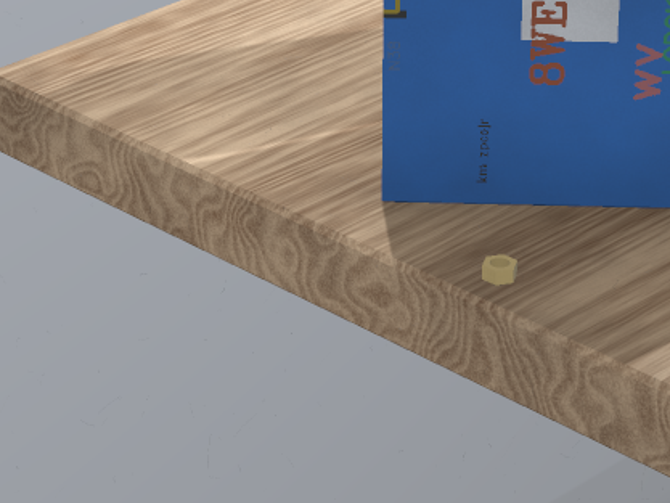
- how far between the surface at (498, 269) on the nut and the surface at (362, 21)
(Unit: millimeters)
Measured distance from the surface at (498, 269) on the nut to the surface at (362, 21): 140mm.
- I get 140mm.
